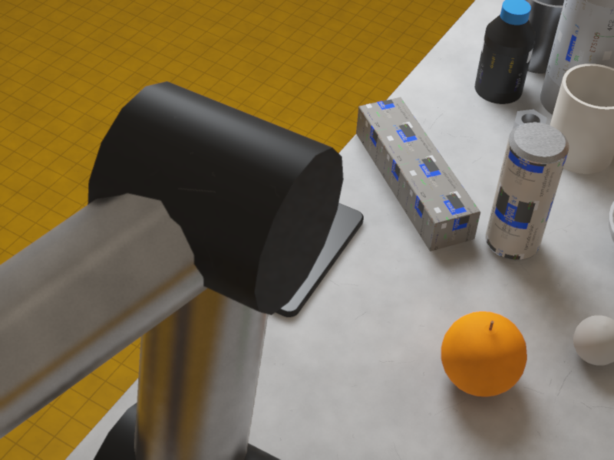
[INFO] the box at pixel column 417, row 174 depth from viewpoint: 101.3 centimetres
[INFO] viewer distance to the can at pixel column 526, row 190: 92.2 centimetres
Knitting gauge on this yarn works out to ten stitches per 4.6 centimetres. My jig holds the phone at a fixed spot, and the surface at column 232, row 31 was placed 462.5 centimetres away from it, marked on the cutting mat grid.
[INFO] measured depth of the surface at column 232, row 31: 462.5 centimetres
